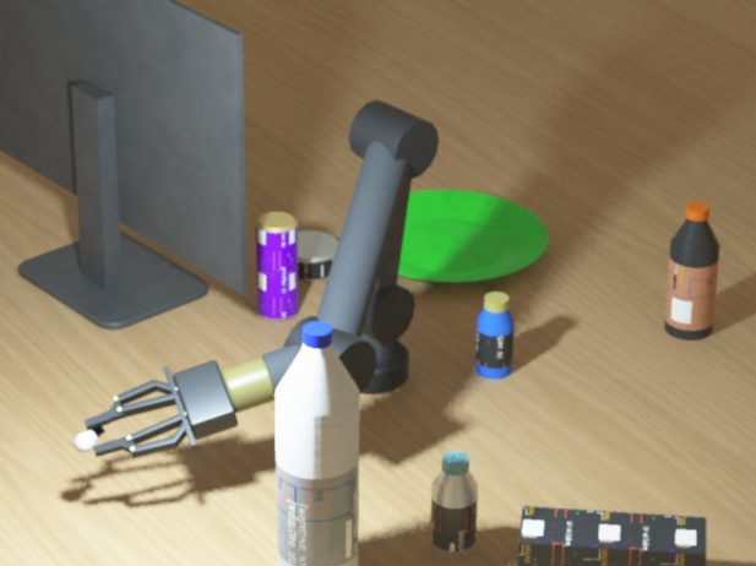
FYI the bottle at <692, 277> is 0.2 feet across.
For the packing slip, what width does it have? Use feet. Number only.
0.2
